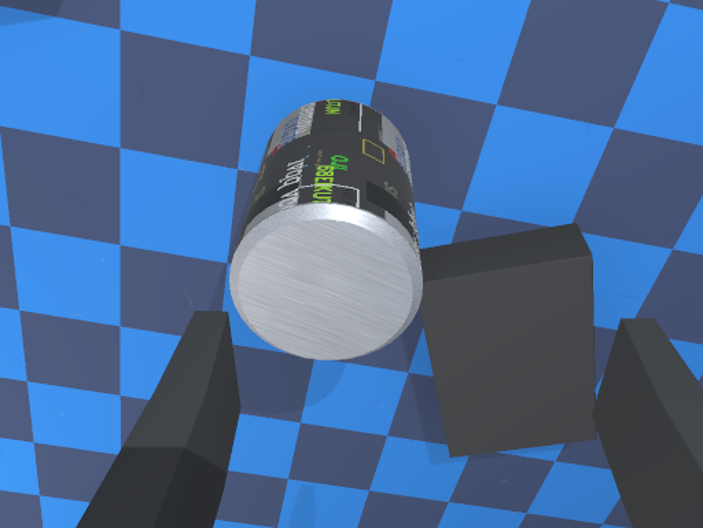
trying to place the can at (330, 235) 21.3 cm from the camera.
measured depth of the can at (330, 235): 23.9 cm
